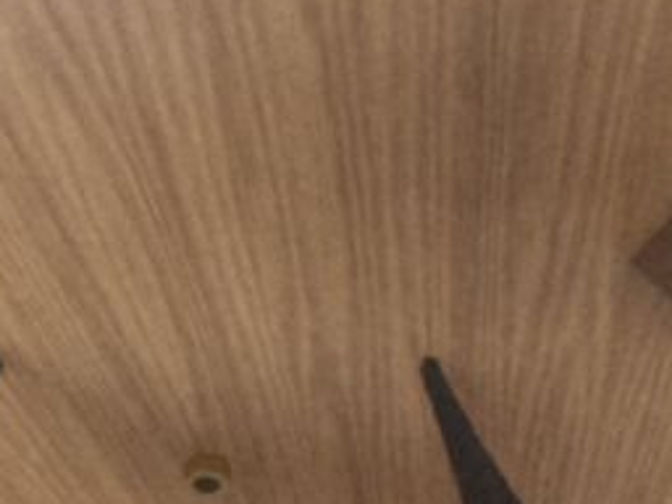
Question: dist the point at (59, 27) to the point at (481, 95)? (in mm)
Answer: Around 73 mm.

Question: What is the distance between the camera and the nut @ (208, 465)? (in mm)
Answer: Around 136 mm.

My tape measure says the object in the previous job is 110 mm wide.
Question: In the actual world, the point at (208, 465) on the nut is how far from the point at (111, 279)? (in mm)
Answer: Around 65 mm.

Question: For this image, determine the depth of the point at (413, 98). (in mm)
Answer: Around 98 mm.

